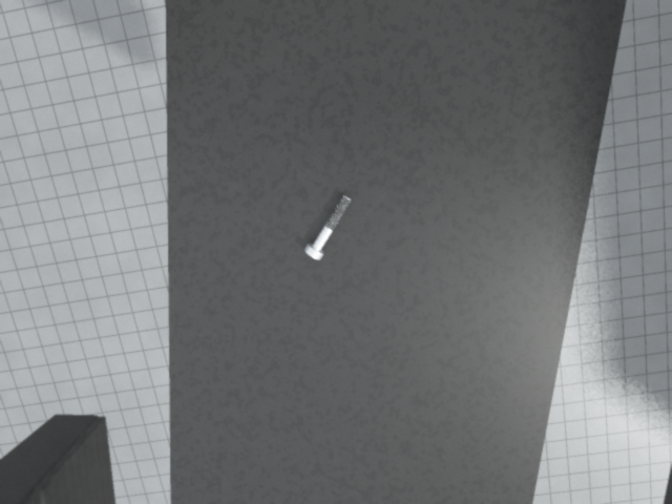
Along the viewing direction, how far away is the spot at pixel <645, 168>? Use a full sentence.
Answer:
The depth of the spot at pixel <645, 168> is 10.9 inches.
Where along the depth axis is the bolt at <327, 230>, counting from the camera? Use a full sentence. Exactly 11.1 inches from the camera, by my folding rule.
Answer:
The z-distance from the camera to the bolt at <327, 230> is 11.1 inches.
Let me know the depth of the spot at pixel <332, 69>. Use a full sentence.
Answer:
The depth of the spot at pixel <332, 69> is 10.6 inches.
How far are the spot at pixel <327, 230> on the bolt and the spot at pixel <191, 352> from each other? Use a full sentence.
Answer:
Between the spot at pixel <327, 230> on the bolt and the spot at pixel <191, 352>, the distance is 4.8 inches.
